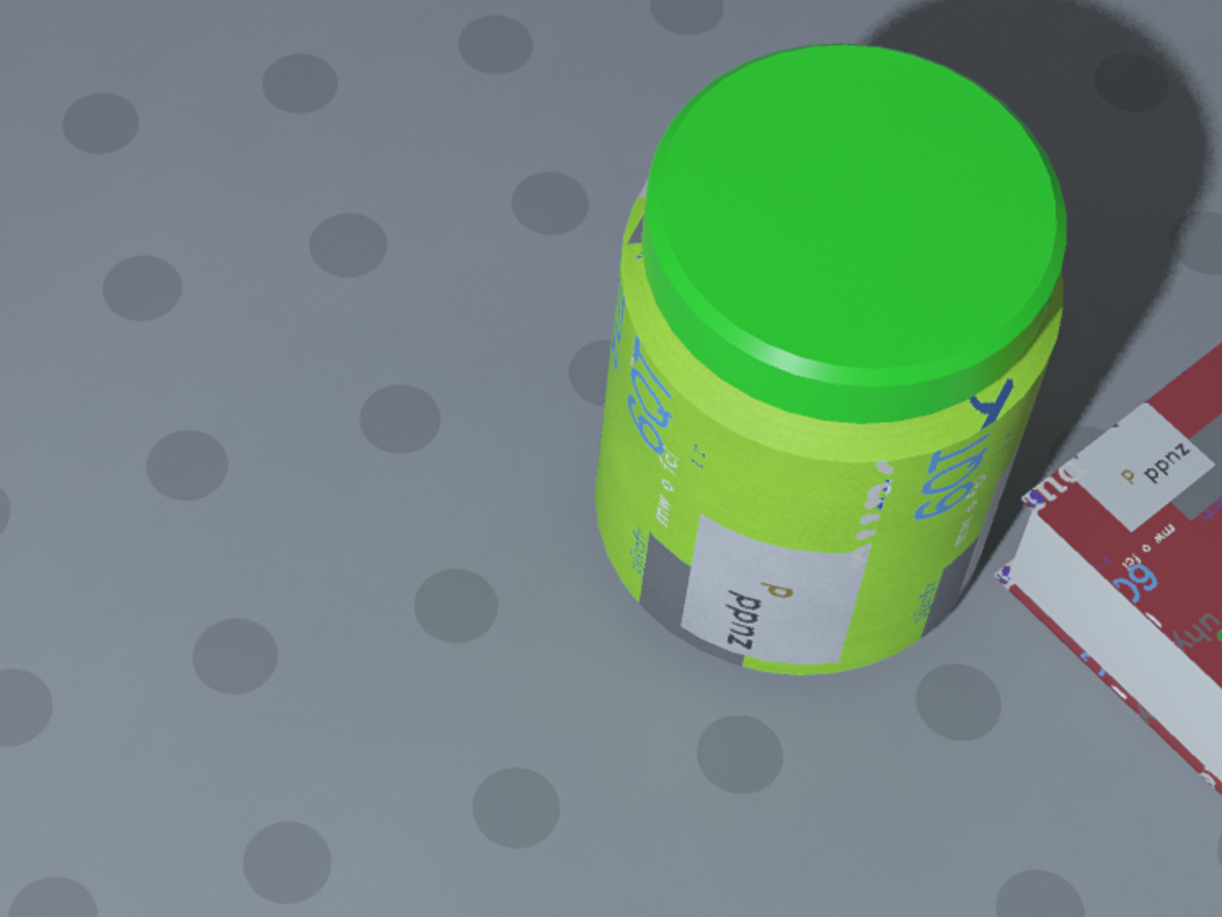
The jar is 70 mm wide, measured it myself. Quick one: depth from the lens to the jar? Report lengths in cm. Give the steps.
True size ≈ 7.0 cm (as stated)
Edge pixels: (616, 290), (1025, 426)
Apparent size = √((1025 − 616)² + (426 − 290)²) = 431 px
Focal length ≈ 2950 px
Depth = focal length × true size ÷ apparent size = 2950 × 7.0 ÷ 431 = 47.9 cm
